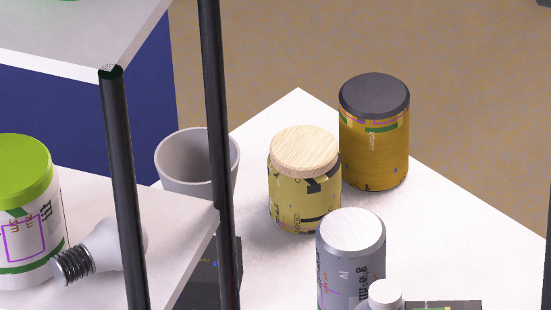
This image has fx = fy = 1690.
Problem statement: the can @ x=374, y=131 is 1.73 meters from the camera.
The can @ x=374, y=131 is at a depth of 1.73 meters.
